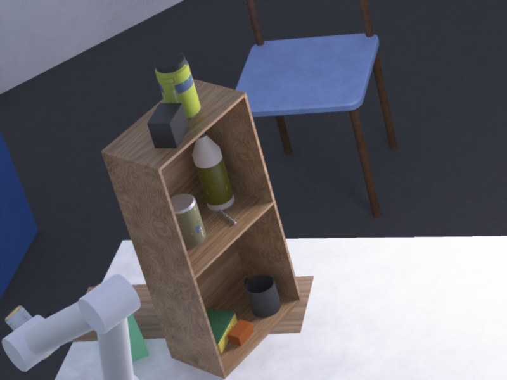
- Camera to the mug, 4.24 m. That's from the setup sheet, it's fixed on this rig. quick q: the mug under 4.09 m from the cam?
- Nope
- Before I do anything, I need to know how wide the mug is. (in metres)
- Approx. 0.08 m
